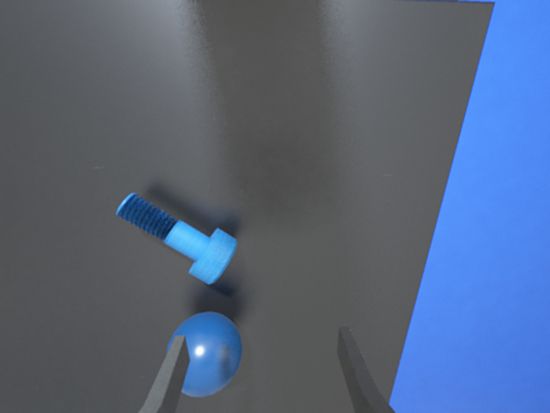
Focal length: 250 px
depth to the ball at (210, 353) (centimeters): 18
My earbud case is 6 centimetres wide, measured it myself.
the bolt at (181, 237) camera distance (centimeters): 18
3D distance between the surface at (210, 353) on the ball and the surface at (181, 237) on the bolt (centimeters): 9
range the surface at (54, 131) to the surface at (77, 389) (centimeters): 26
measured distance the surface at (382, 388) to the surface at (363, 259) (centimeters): 16
